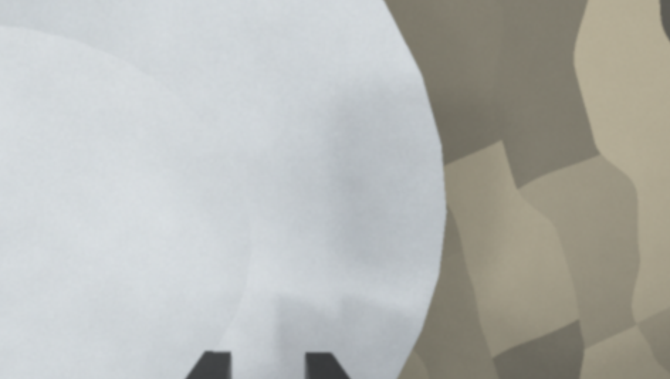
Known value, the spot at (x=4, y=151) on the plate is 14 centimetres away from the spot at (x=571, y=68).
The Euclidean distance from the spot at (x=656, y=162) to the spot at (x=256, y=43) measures 13 centimetres.
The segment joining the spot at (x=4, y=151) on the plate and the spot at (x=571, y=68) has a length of 14 centimetres.
